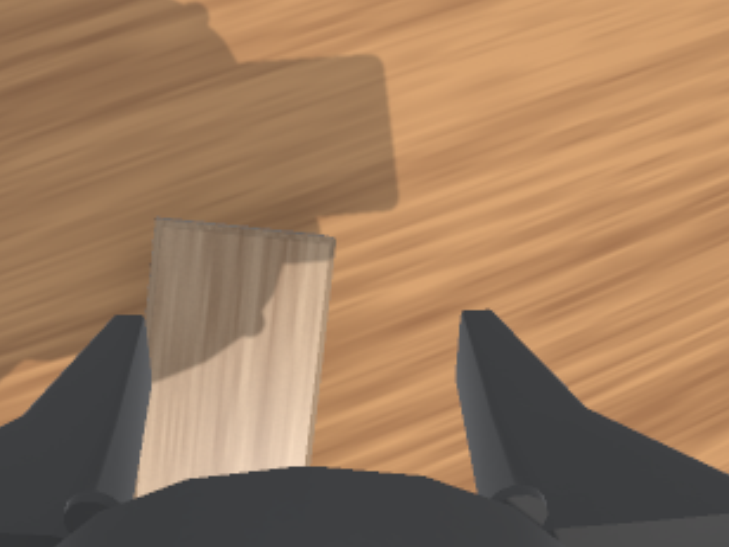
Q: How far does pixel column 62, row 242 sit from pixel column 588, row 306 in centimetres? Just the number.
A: 11.5
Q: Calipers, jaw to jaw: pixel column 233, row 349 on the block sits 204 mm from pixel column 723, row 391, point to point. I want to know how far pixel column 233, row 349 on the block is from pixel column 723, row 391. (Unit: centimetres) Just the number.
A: 20.4
